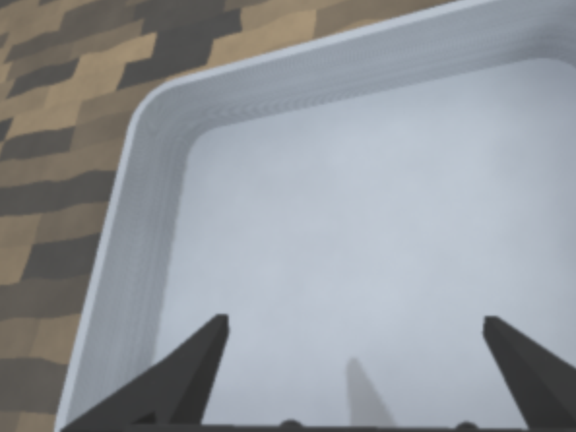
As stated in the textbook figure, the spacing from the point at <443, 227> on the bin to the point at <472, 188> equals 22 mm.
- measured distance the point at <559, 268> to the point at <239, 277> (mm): 141
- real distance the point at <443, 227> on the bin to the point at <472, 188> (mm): 22
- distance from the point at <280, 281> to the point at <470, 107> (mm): 125
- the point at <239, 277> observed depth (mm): 200
